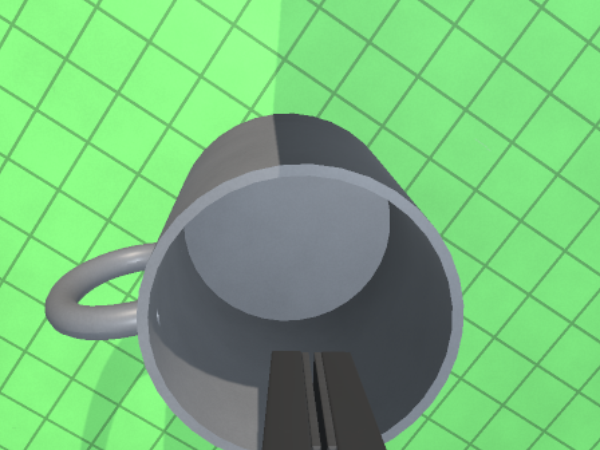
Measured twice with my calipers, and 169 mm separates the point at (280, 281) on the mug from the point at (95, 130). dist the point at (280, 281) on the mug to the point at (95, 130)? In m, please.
0.169 metres

